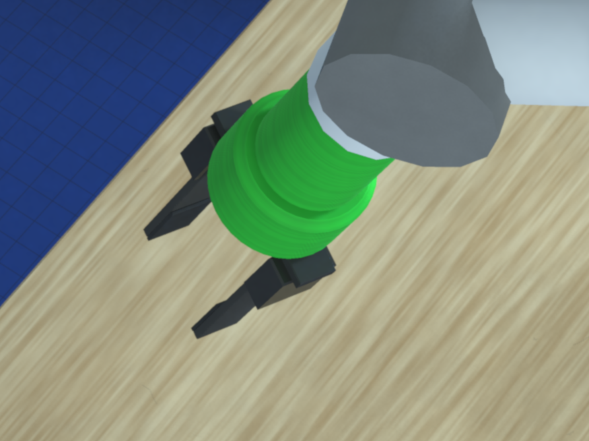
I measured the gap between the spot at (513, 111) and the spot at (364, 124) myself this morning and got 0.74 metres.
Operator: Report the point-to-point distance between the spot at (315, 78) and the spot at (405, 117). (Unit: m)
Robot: 0.07 metres.
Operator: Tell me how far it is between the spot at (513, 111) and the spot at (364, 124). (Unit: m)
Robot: 0.74 metres.
